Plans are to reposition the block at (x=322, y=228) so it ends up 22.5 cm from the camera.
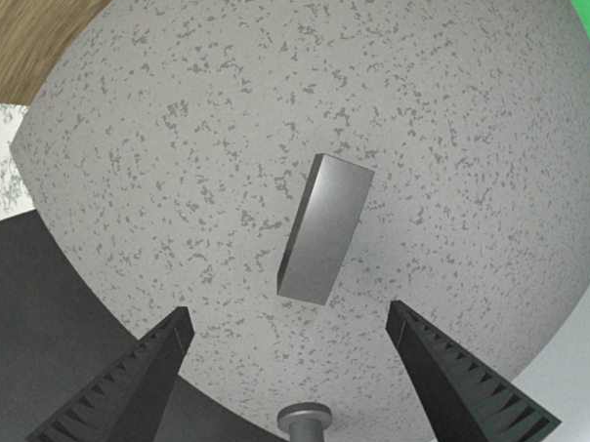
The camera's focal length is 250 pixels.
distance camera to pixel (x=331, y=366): 29.9 cm
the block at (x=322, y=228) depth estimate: 20.3 cm
